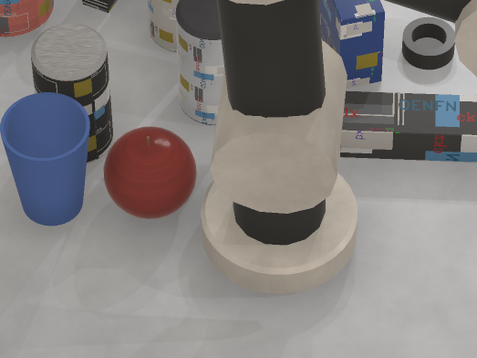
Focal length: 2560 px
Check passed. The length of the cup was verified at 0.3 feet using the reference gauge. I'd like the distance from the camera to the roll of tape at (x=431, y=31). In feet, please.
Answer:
The depth is 6 feet.
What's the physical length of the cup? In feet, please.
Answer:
That's given as 0.3 feet.
